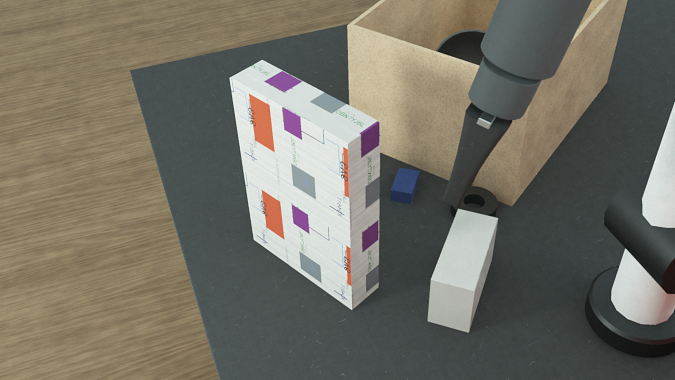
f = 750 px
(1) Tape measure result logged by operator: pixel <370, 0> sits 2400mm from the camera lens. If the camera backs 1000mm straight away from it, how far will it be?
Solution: 3400mm
